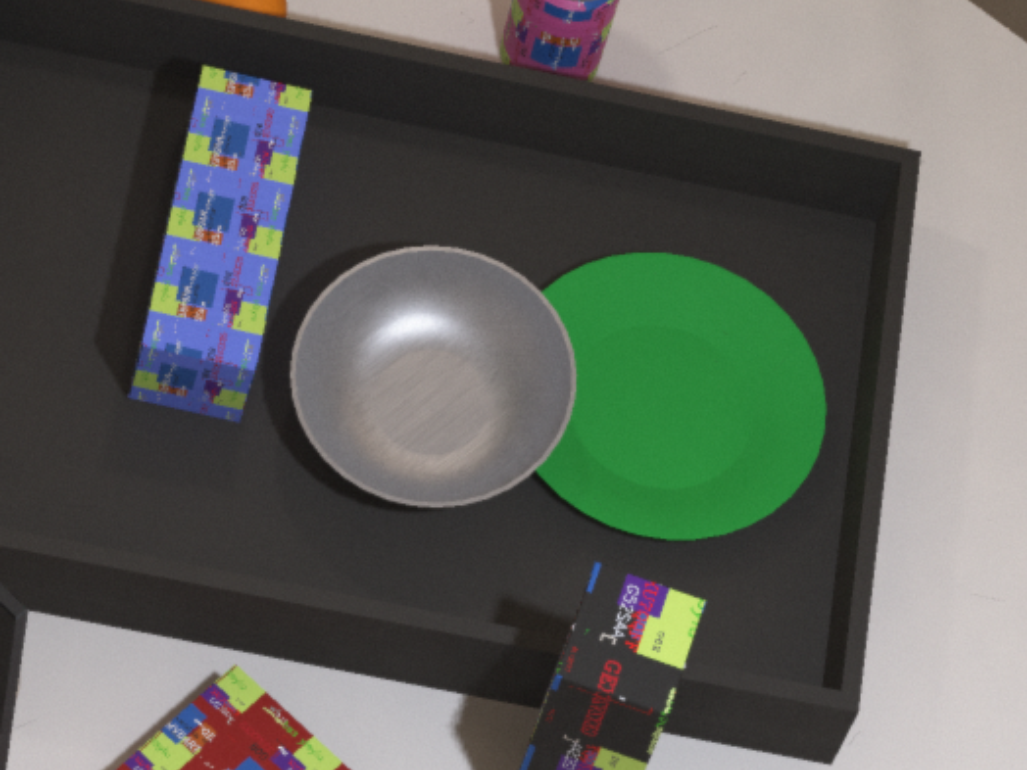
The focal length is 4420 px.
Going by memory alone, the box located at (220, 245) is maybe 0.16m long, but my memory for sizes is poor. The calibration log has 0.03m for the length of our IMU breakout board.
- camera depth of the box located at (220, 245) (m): 2.67
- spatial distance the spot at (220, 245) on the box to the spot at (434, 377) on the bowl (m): 0.15
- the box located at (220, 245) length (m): 0.21
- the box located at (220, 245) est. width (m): 0.07
